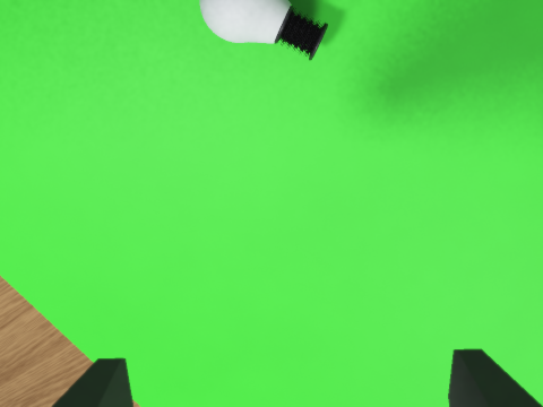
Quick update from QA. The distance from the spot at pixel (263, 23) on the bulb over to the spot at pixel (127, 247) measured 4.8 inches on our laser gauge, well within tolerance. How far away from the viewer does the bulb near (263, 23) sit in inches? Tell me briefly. The depth is 7.1 inches.
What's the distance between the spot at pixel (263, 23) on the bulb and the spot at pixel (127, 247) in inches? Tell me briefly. I get 4.8 inches.
